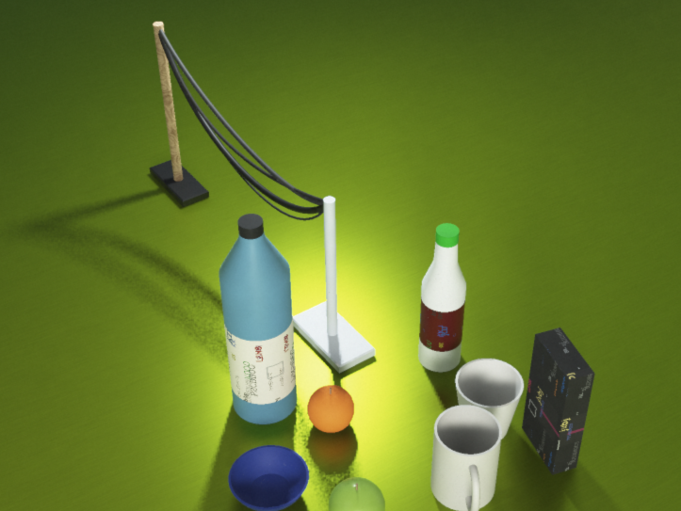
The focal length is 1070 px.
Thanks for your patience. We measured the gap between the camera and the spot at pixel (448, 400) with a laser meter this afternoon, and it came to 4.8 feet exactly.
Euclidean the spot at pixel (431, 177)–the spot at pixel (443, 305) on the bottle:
1.6 feet
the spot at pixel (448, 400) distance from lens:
4.8 feet
